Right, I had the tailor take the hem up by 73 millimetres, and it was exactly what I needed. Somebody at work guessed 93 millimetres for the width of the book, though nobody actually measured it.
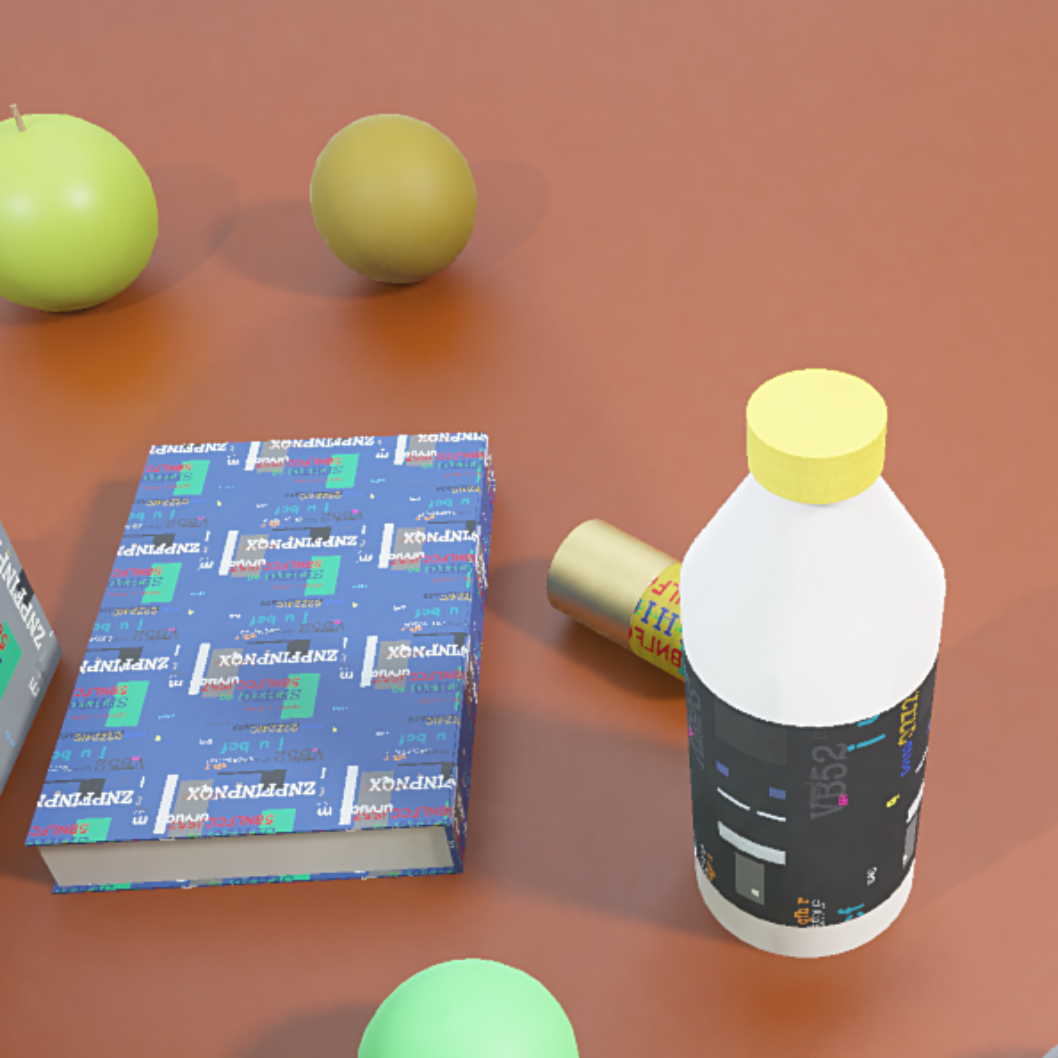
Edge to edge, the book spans 121 millimetres.
